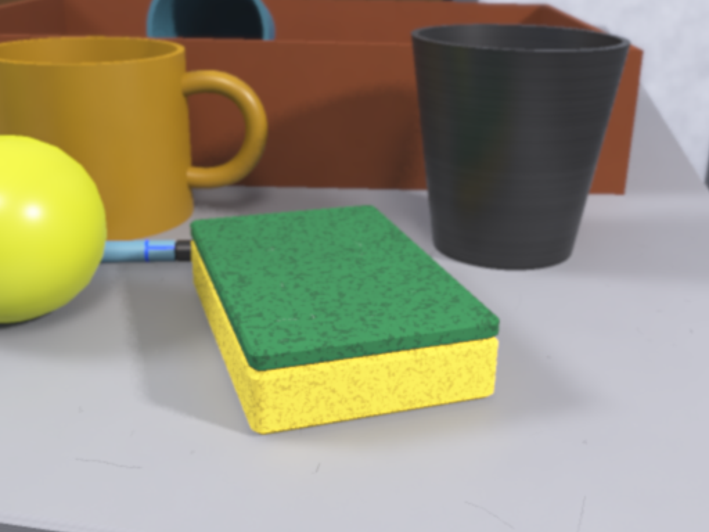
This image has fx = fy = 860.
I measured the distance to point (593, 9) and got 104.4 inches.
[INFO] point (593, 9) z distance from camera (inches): 104.4
